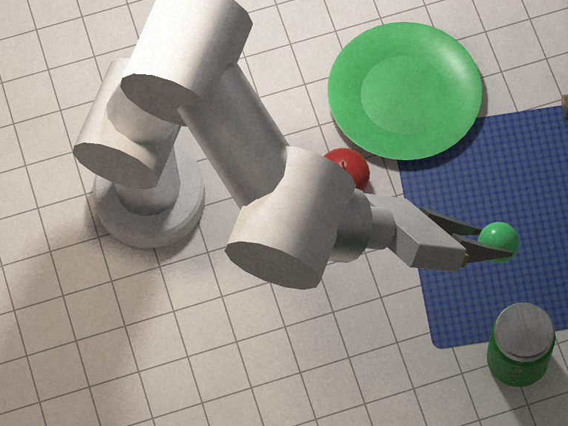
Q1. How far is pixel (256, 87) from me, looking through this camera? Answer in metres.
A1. 2.3 metres.

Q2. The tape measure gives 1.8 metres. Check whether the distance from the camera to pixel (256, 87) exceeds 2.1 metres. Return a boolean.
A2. False

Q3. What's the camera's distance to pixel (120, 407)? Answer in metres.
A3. 1.7 metres.

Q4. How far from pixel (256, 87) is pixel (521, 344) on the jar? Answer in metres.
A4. 0.4 metres.

